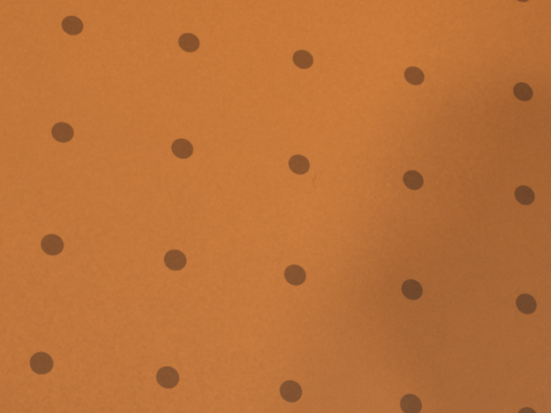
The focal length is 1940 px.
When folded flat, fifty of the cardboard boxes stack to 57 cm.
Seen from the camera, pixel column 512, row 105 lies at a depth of 81 cm.
